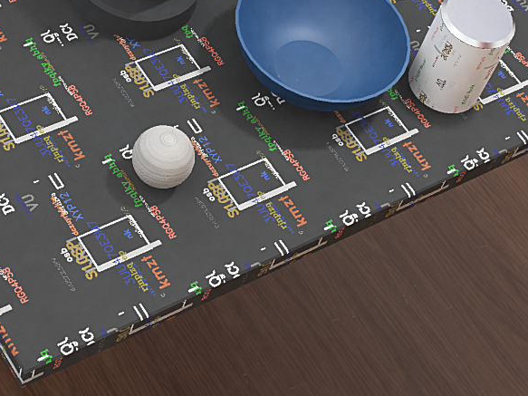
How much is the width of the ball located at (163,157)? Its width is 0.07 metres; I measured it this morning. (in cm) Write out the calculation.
Actual size = 7.0 cm, as given
There's nothing to calculate: the width is 7.0 cm.
